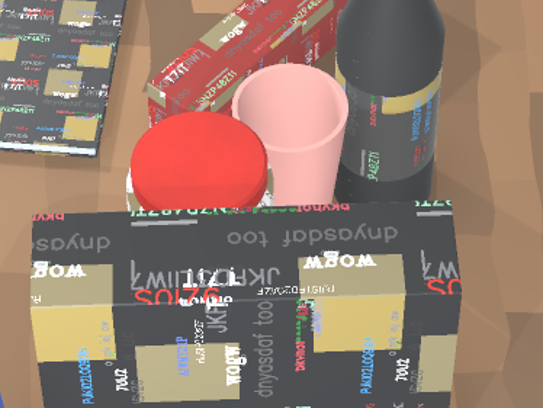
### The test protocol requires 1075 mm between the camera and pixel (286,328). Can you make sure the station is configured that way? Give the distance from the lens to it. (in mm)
That's 1157 mm.

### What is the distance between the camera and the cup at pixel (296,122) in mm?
Maybe 1326 mm.

